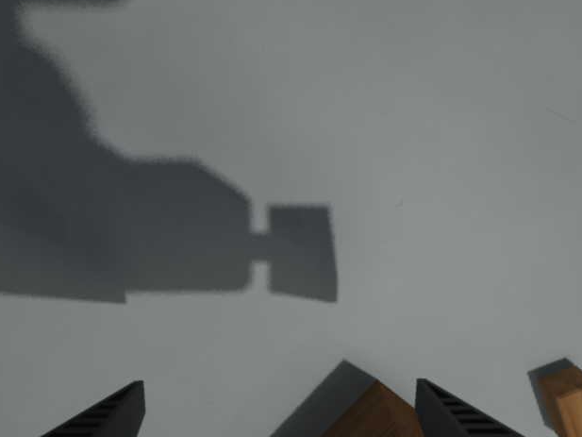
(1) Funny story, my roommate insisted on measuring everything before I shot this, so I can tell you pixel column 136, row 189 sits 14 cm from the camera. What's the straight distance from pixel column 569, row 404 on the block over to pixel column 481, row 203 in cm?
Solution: 8
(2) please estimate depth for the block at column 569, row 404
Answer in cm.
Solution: 15
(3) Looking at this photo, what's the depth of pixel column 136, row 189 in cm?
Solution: 14
